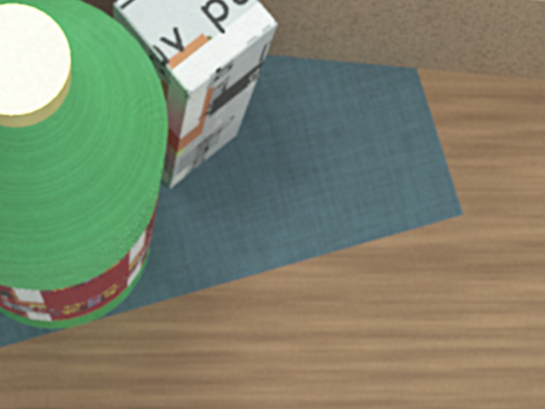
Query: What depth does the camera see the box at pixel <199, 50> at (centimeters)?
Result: 53.5
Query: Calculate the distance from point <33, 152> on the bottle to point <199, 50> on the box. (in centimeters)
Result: 12
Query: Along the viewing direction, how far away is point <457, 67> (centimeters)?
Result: 73.3
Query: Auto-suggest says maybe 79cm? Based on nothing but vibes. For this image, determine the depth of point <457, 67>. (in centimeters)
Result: 73.3
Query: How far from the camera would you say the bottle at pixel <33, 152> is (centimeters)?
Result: 43
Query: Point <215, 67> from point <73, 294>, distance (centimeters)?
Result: 10.8
